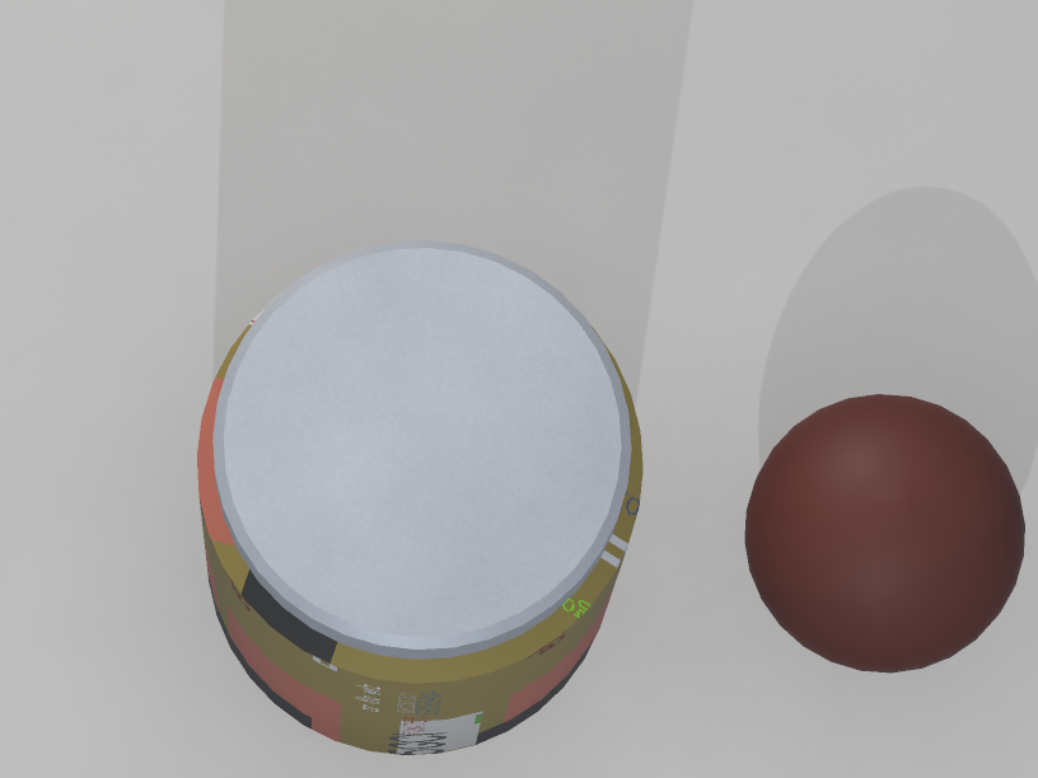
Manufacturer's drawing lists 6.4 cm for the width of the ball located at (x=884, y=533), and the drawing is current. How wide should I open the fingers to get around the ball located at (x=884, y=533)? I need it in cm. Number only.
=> 6.4
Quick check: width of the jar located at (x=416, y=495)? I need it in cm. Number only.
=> 9.5
